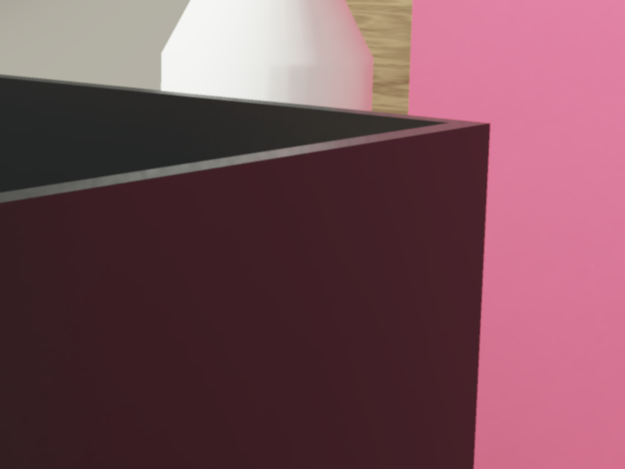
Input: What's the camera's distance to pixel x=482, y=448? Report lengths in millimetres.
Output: ~1060 mm
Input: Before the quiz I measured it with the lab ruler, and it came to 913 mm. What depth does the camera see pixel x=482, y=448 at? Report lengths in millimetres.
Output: 913 mm
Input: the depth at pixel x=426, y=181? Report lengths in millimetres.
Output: ~455 mm
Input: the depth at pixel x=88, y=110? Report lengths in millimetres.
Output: ~562 mm
